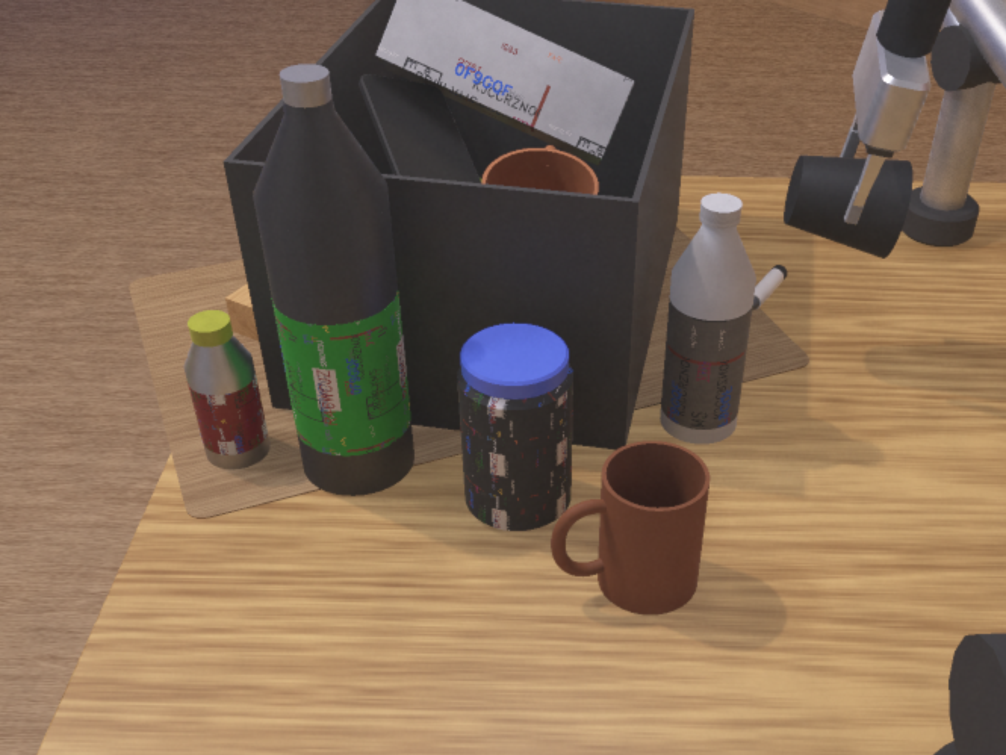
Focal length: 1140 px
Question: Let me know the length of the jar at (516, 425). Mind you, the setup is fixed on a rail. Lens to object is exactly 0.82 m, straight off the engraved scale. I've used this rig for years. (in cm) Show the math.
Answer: Depth = 82.0 cm, as given
Edge pixels: (515, 324), (515, 530)
Apparent size = 530 - 324 = 206 px
Real size = depth * apparent size / focal length = 82.0 * 206 / 1140 = 14.8 cm
